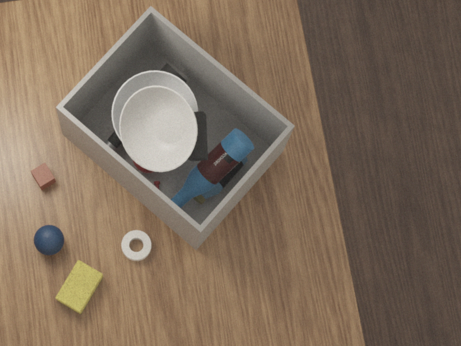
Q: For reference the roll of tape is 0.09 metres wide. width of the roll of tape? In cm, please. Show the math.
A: Physical size = 9.0 cm (from the question)
There's nothing to calculate: the width is 9.0 cm.
